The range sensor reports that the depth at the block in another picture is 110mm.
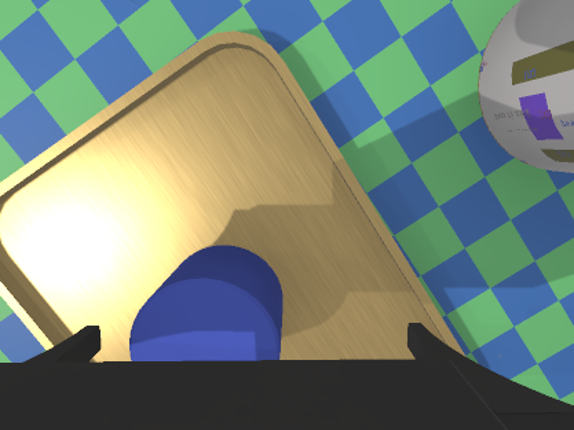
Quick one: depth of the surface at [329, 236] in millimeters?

Approximately 152mm.

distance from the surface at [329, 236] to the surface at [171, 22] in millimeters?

Approximately 98mm.

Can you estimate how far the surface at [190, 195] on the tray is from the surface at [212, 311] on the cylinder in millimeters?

Approximately 52mm.

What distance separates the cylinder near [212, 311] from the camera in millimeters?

Approximately 115mm.

